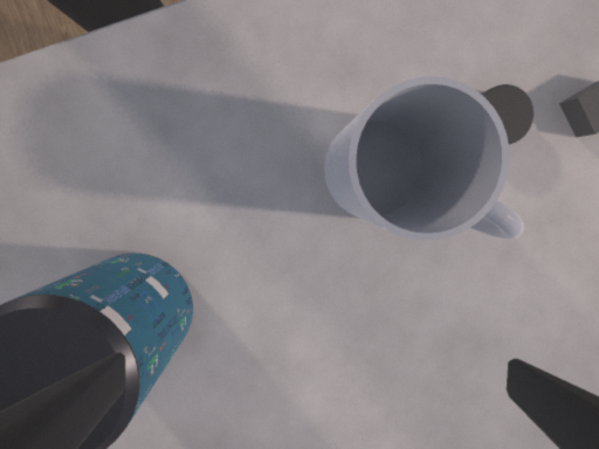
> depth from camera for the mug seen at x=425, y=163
26.2cm
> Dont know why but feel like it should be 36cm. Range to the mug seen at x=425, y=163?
26.2cm
